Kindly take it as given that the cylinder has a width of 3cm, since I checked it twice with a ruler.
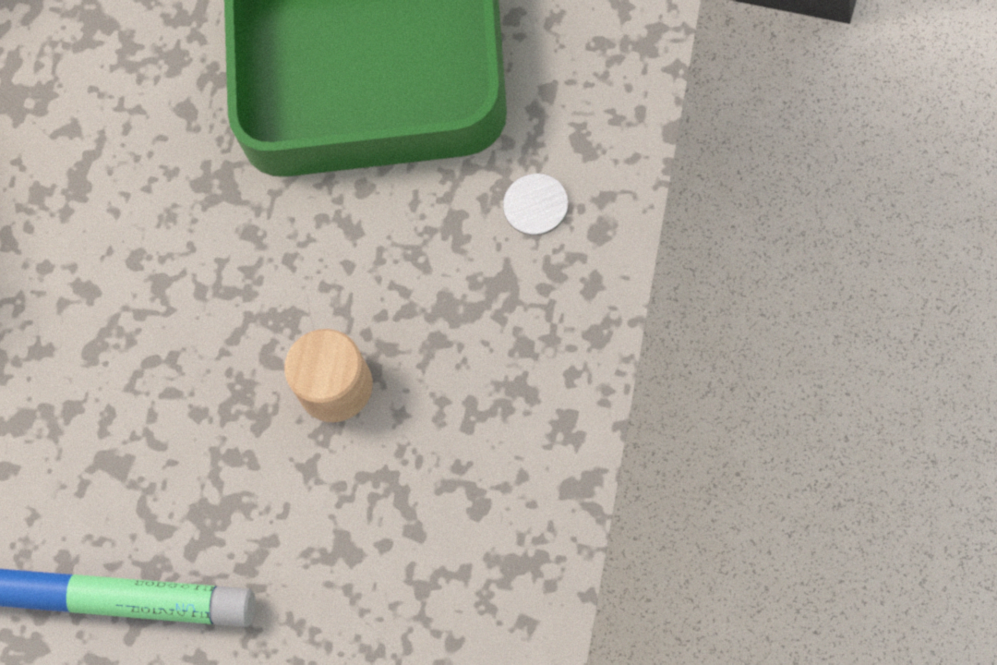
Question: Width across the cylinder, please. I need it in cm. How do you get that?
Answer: Actual size = 3.0 cm (given)
So the width is 3.0 cm.
